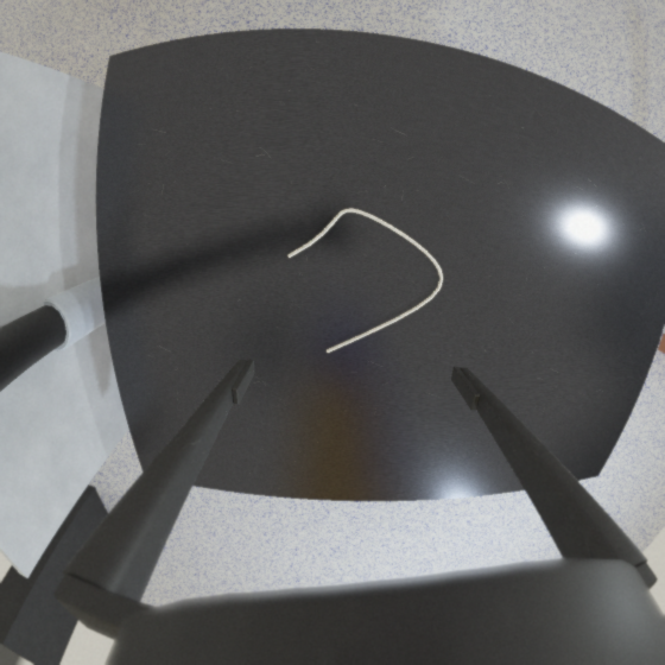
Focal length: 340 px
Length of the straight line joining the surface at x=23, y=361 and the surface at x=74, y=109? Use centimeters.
42.6 centimeters

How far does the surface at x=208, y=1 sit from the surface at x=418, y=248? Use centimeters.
138.3 centimeters

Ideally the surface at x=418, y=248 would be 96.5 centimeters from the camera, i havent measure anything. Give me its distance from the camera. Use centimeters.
40.5 centimeters

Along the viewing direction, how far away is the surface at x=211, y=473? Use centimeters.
54 centimeters

